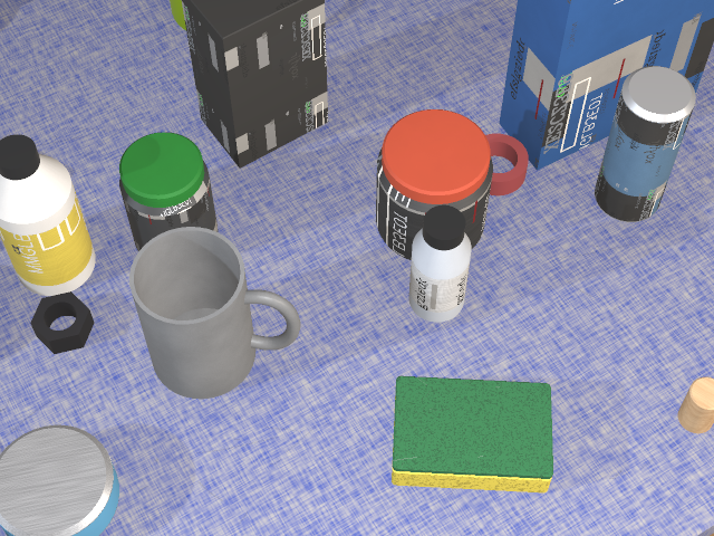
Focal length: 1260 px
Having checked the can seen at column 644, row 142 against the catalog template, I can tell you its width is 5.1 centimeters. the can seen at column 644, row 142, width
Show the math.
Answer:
True size: about 5.1 cm (from the question)
So the width is 5.1 cm.
